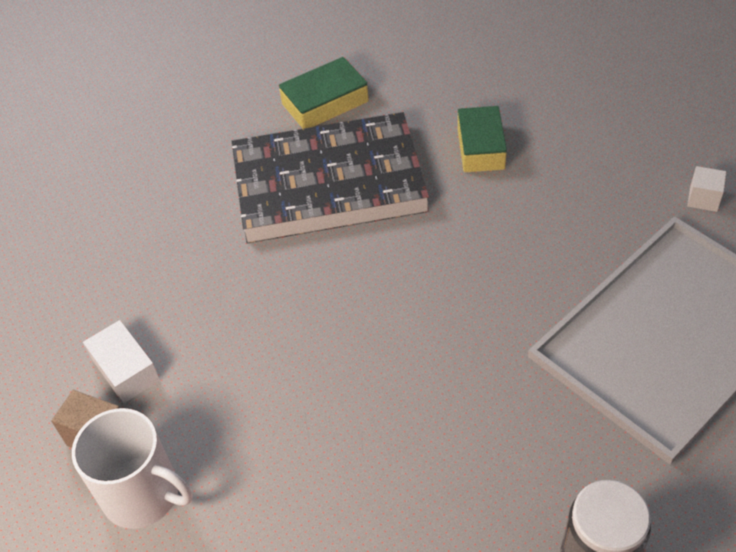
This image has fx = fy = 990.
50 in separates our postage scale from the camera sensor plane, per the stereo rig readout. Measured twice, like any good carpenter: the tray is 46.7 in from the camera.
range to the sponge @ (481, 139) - 53.4 in
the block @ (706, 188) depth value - 50.5 in
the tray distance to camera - 46.7 in
